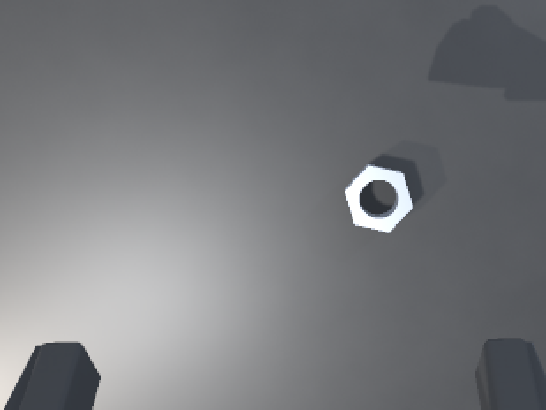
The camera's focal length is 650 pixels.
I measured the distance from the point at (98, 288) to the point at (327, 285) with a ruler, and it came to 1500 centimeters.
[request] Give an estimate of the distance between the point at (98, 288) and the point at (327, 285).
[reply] It looks closer to 13 centimeters, so I'd double-check that 1500 centimeters.
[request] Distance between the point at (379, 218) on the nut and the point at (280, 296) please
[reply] 7.3 centimeters
